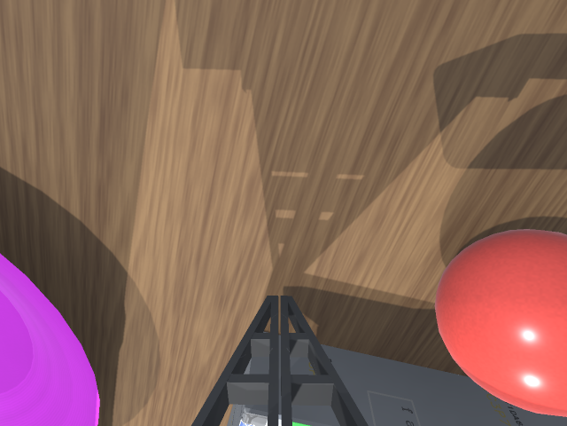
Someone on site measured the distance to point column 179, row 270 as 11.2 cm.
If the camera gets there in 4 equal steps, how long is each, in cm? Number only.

2.8

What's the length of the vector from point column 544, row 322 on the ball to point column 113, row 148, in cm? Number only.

10.8

